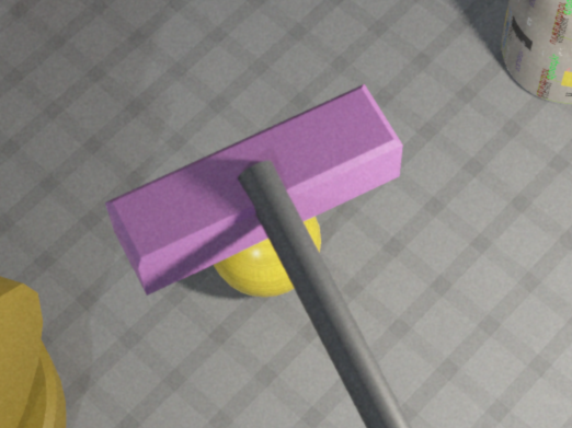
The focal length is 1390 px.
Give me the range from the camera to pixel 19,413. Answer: The camera is 63.6 cm from pixel 19,413.
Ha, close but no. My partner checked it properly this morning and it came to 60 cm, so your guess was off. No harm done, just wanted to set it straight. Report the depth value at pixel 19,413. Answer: That's given as 60 cm.
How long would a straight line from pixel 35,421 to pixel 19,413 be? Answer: It comes to 1.9 cm.
